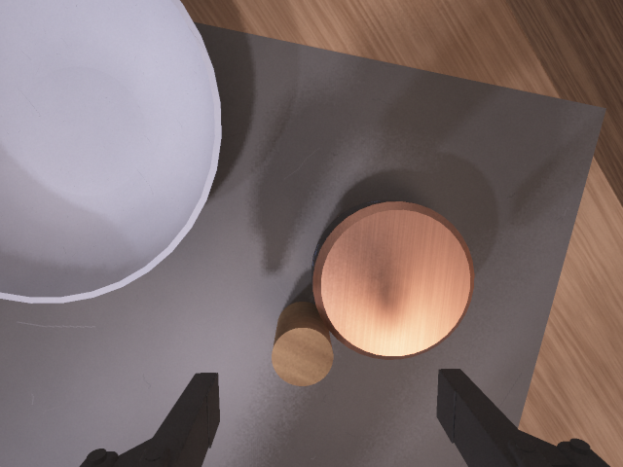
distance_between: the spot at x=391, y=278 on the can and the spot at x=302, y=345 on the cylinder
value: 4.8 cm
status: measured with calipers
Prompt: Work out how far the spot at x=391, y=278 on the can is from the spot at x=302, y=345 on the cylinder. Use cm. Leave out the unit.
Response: 4.8

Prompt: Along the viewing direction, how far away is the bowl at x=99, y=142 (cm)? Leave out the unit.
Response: 17.2

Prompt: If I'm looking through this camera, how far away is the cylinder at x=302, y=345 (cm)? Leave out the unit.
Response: 15.4

